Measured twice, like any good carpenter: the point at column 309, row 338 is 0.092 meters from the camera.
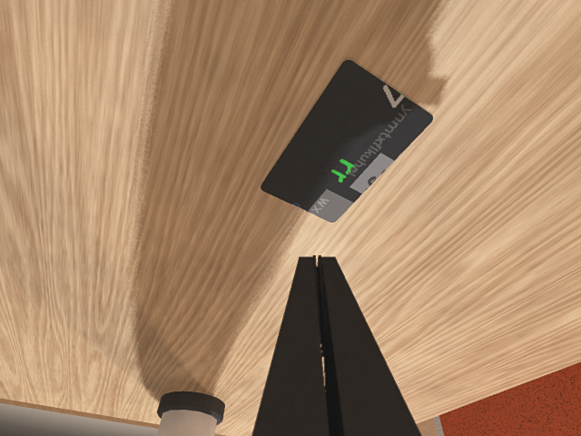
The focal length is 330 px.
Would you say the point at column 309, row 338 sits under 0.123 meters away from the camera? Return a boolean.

true

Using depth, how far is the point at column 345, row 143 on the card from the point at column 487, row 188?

0.092 meters

